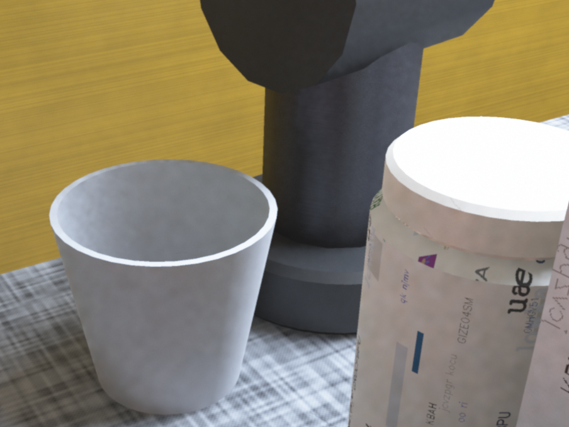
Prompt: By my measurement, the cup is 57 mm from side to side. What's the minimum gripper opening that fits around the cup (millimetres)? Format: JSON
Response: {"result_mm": 57}

